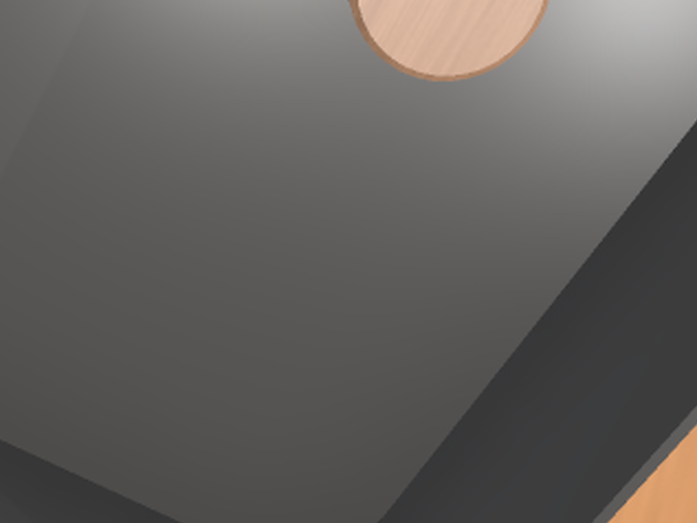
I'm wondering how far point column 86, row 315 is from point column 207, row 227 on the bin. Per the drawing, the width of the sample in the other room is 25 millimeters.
37 millimeters
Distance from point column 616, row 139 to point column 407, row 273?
55 millimeters
